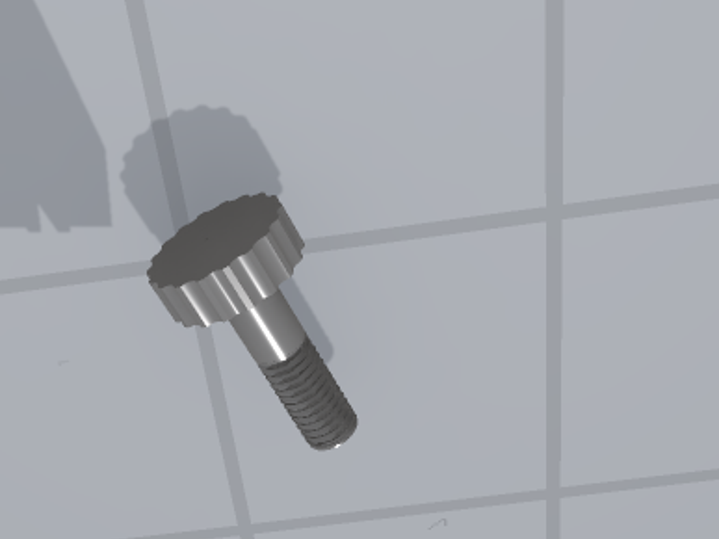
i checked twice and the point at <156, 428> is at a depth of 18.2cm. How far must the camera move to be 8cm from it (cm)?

10.2cm

